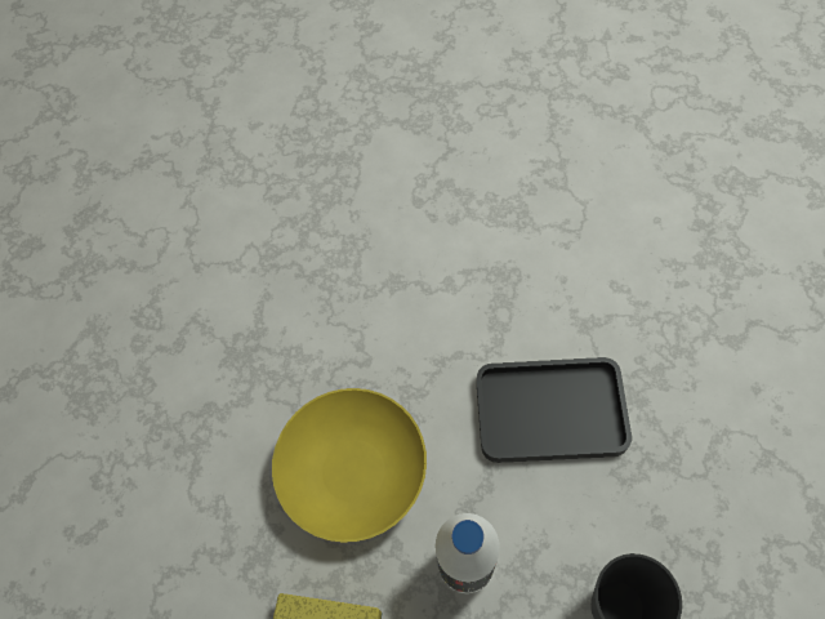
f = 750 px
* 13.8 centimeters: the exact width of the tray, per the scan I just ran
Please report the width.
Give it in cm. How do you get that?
True span ≈ 13.8 cm (from the question)
There's nothing to calculate: the width is 13.8 cm.
